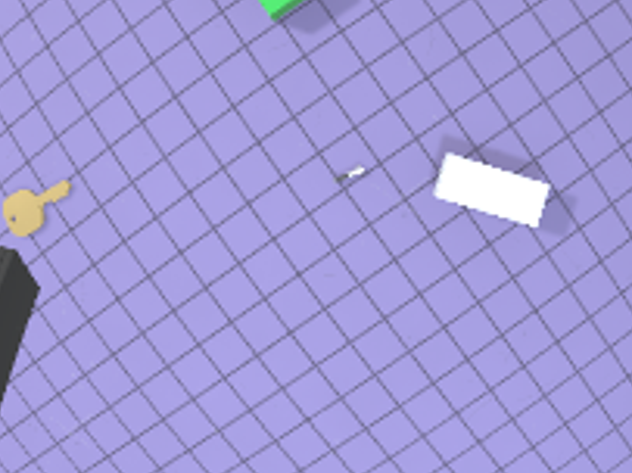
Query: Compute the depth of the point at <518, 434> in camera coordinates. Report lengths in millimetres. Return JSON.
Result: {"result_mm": 414}
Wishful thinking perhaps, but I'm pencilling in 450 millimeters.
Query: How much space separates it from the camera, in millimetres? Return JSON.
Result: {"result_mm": 414}
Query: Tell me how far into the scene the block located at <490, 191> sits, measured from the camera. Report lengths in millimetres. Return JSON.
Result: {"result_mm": 378}
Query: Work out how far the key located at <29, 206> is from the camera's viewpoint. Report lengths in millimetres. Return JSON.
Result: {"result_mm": 408}
